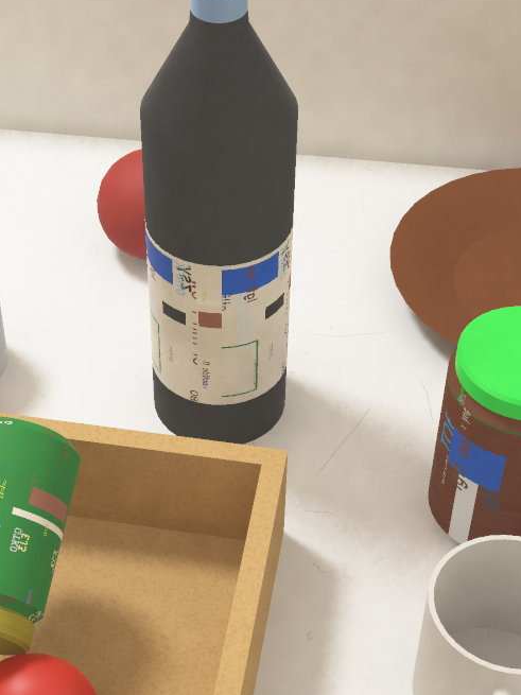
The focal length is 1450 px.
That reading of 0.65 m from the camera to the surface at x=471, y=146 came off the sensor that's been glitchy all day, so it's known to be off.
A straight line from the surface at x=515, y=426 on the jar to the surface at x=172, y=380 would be 0.23 m long.
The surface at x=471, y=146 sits 1.14 m from the camera.
